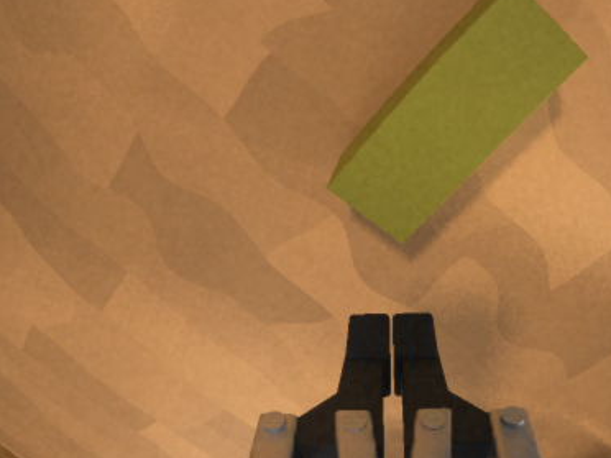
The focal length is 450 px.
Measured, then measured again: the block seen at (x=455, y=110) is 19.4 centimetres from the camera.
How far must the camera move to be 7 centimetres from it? 12.4 centimetres.
